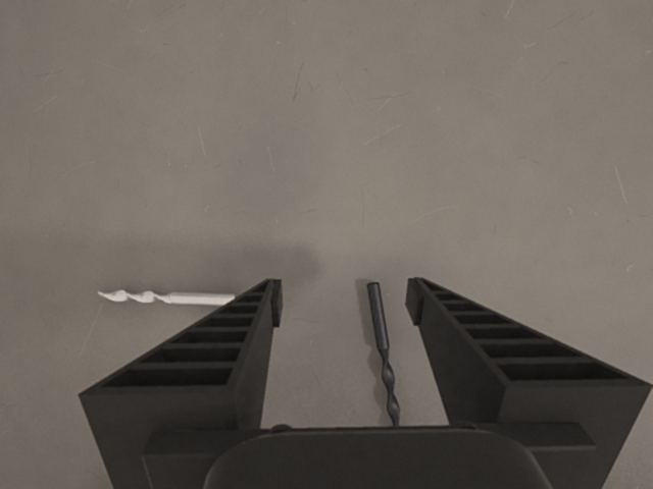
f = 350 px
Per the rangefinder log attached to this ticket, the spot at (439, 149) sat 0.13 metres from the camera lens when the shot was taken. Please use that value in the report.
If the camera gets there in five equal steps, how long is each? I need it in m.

0.026 metres

